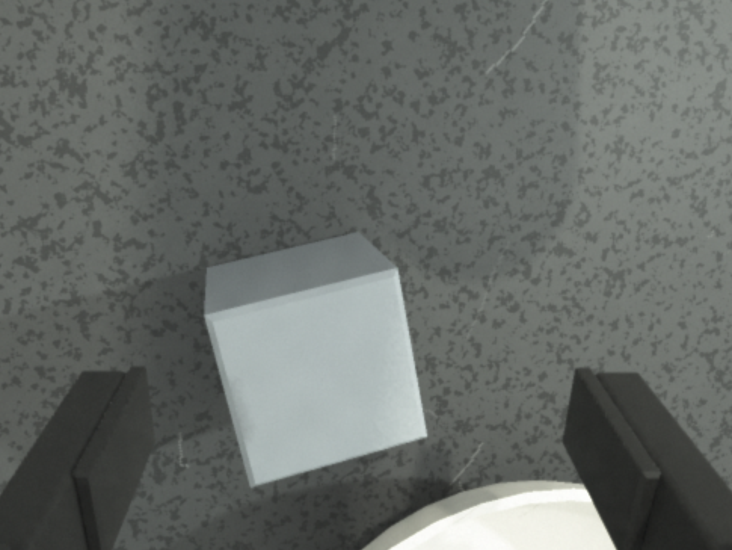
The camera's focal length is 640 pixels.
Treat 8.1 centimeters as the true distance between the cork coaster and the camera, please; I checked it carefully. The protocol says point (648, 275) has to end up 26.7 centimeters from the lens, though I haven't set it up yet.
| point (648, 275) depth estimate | 19.2 centimeters |
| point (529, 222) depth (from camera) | 17.8 centimeters |
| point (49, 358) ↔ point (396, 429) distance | 8.9 centimeters |
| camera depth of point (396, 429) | 14 centimeters |
